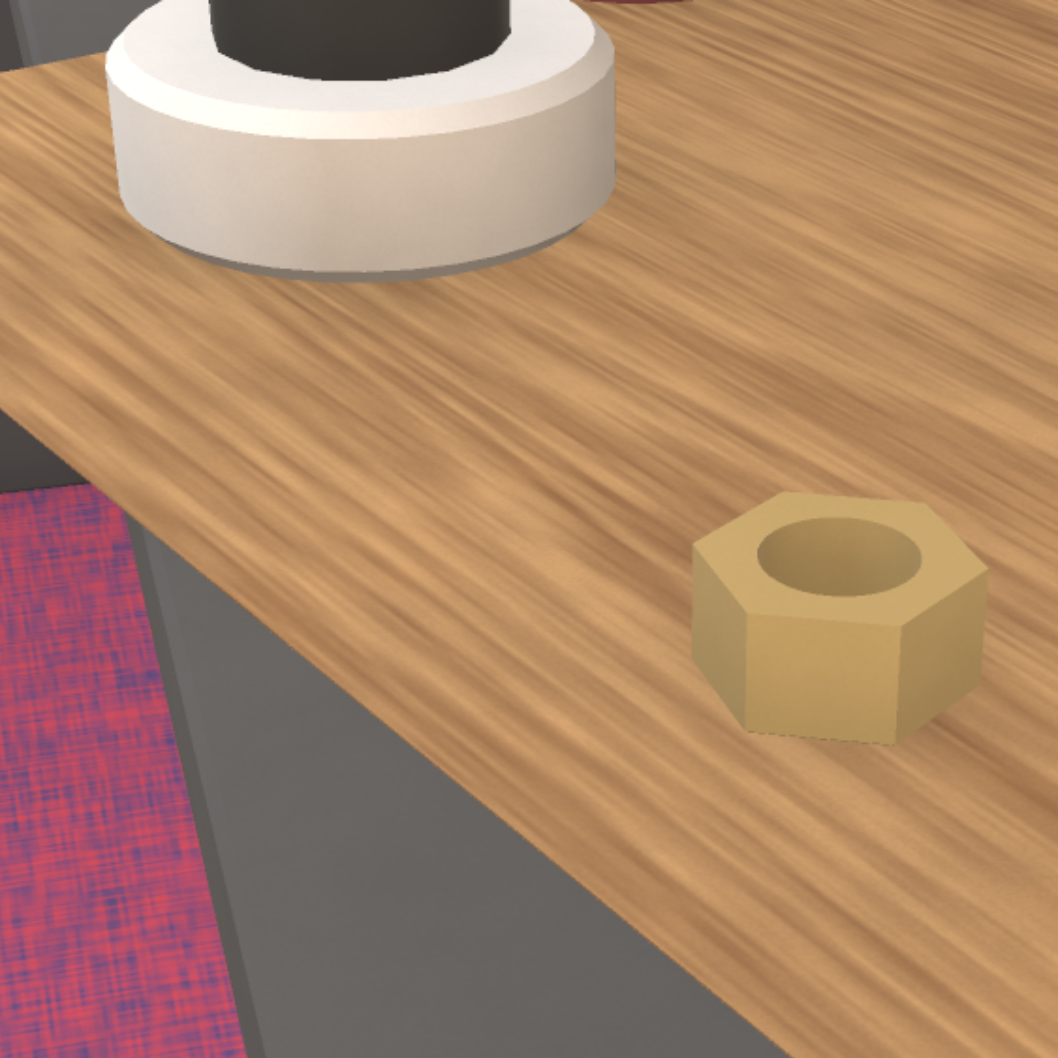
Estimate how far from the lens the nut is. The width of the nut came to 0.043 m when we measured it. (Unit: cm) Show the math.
True span: about 4.3 cm (your figure)
Opposite edges: (693, 606), (983, 630)
Span in pixels = sqrt((983 - 693)^2 + (630 - 606)^2) = 291 px
Focal length: about 2720 px
Distance from the camera = focal length * true span / span in pixels = 2720 * 4.3 / 291 = 40.2 cm
